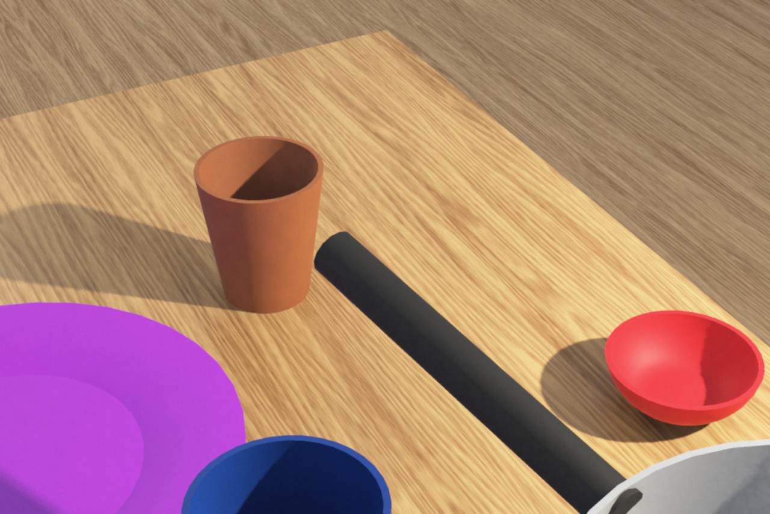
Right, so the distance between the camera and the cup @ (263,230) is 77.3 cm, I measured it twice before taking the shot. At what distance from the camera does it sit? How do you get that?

Distance ~ 77.3 cm (as stated)
So the depth is 77.3 cm.
